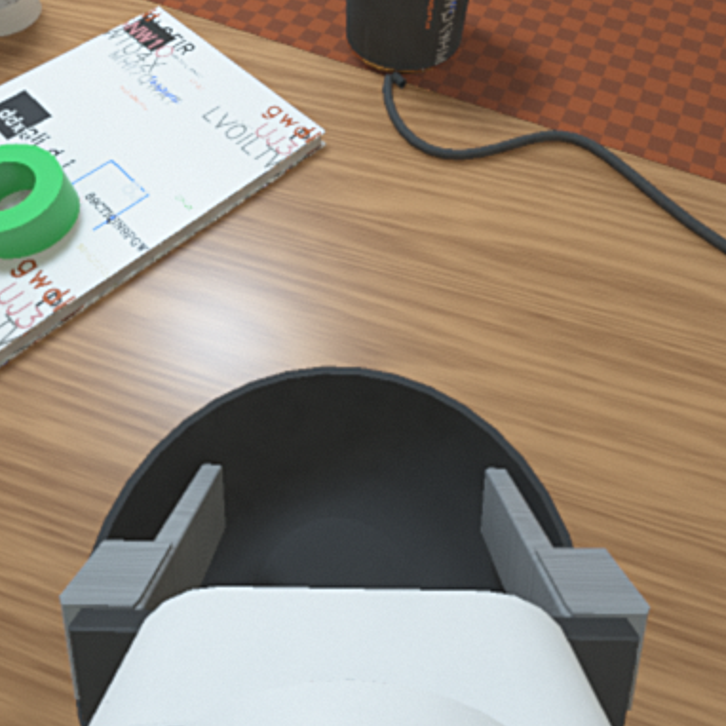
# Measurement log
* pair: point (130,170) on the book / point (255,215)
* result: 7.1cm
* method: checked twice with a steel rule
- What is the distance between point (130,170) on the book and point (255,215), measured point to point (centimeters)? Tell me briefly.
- Straight line: 7.1 cm.
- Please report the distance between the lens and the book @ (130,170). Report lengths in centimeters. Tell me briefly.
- 27.7 cm from the camera.
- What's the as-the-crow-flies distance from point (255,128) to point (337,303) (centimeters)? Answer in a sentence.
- I get 11.8 cm.
